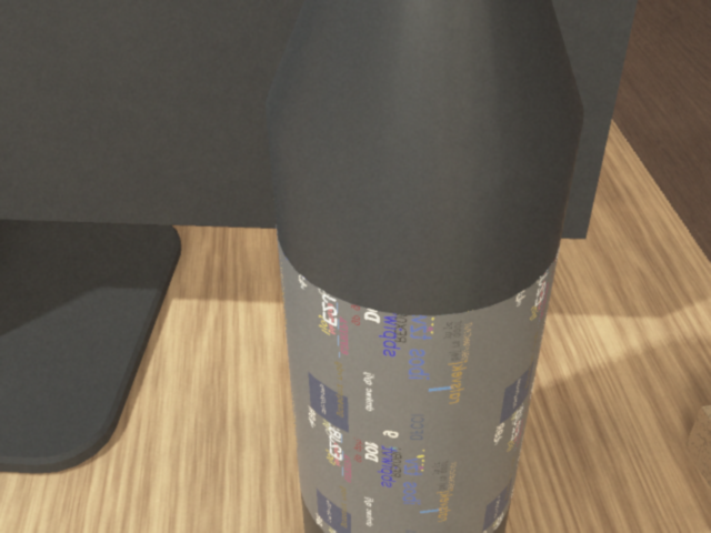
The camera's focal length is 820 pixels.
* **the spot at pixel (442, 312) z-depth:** 191 millimeters.
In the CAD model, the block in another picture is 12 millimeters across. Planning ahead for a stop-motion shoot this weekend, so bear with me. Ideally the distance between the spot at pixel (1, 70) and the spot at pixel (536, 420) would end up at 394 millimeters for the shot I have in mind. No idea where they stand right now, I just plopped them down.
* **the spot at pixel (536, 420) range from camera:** 357 millimeters.
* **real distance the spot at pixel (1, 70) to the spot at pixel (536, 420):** 260 millimeters.
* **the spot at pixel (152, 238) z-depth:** 444 millimeters.
